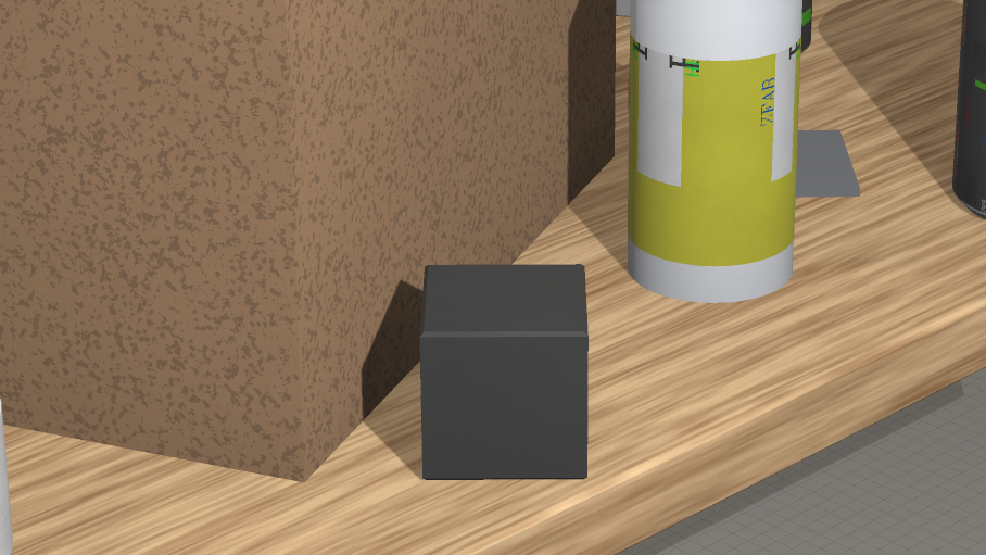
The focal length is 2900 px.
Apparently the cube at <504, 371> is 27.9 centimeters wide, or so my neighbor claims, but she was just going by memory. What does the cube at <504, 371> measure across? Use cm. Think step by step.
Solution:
Distance ~ 93.6 cm
Endpoints: (420, 371), (588, 371)
Size in the image = 588 - 420 = 168 px
Real size = distance * size in the image / focal length = 93.6 * 168 / 2900 = 5.4 cm
